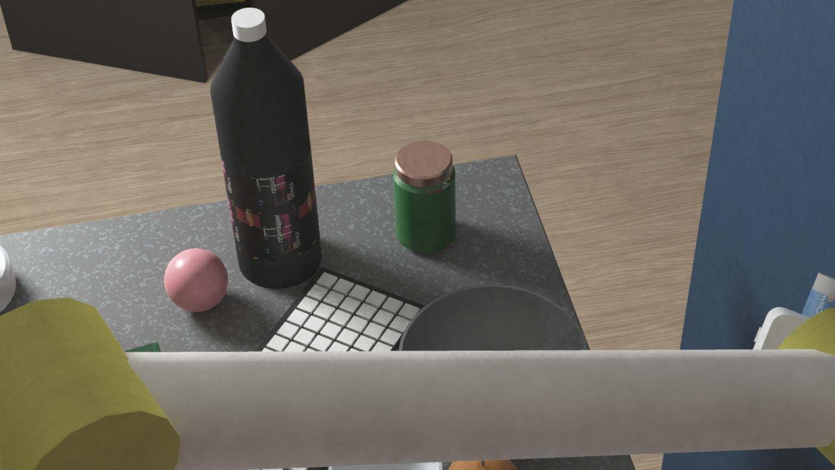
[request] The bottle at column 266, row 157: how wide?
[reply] 0.09 m
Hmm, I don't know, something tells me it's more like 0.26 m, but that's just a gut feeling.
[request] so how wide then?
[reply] 0.09 m
